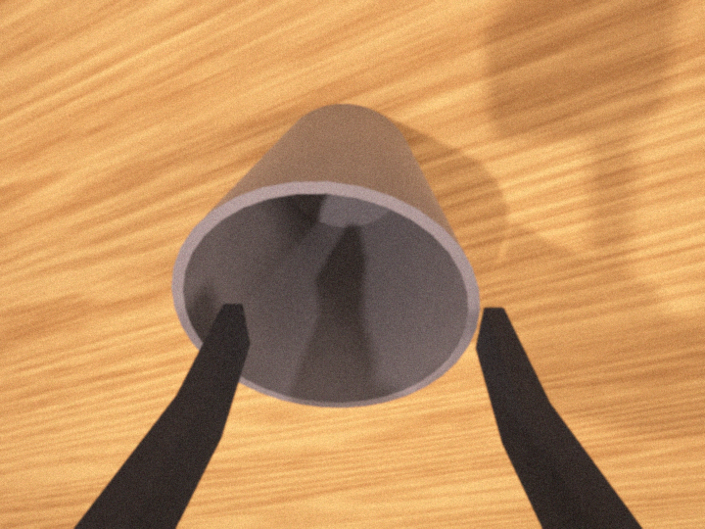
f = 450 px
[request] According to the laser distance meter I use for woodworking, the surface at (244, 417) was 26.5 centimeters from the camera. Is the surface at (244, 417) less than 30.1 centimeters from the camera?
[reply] yep
